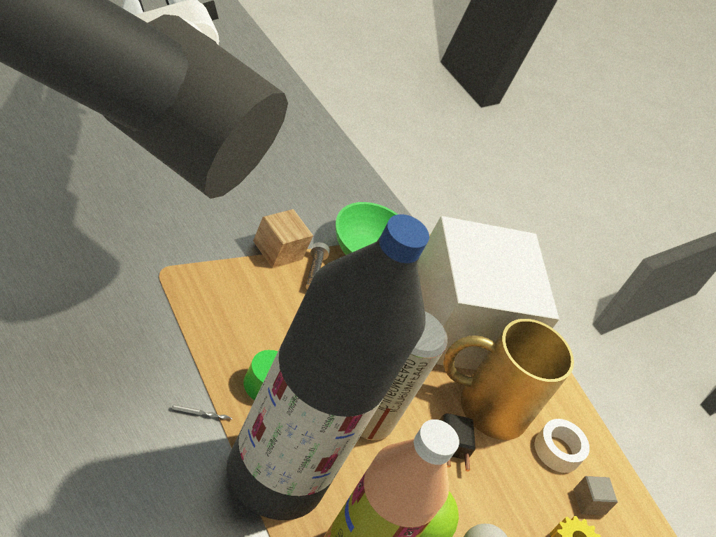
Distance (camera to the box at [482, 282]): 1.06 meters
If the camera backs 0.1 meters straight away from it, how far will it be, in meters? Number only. 1.16
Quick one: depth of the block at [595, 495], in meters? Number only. 1.02
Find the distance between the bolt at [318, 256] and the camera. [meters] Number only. 1.12
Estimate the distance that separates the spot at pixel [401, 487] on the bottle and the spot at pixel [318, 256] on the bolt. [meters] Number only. 0.37
